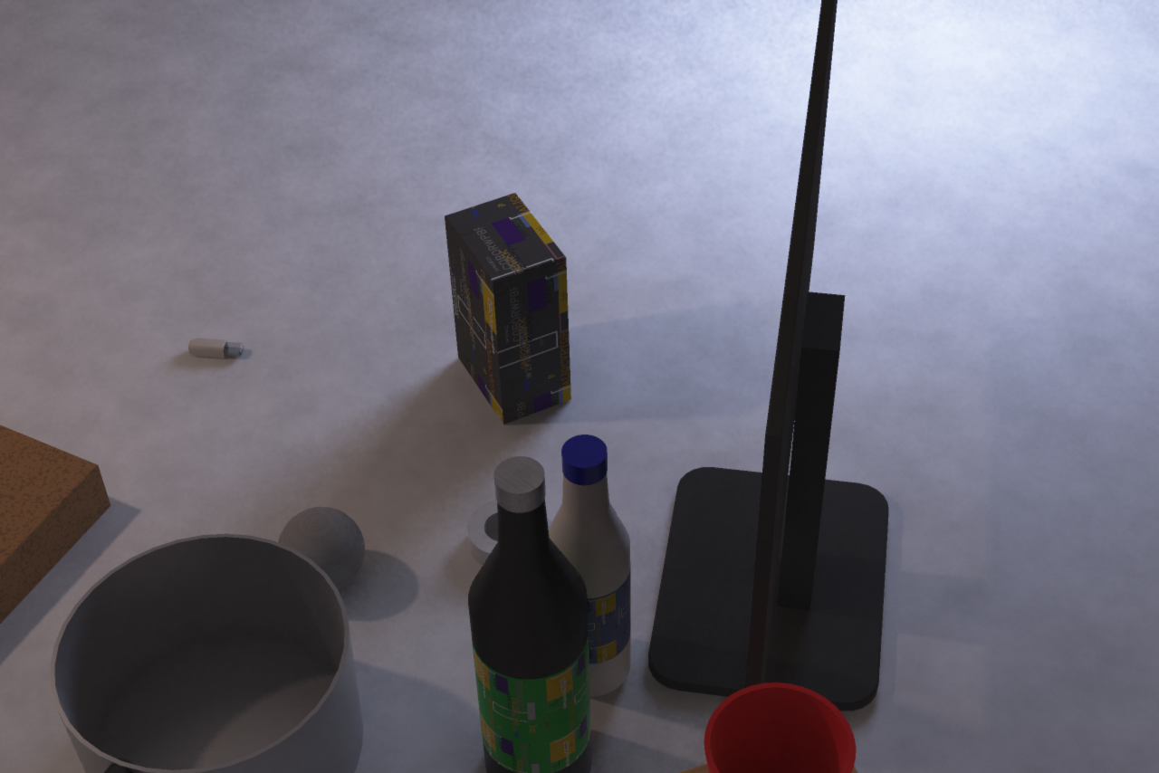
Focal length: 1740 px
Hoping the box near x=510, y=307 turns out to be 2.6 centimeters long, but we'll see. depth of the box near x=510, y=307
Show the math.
Physical size ≈ 18.7 cm
Edges: (501, 198), (522, 417)
Size in pixels = √((522 - 501)² + (417 - 198)²) = 220 px
Distance = focal length · physical size / size in pixels = 1740 · 18.7 / 220 = 147.9 cm
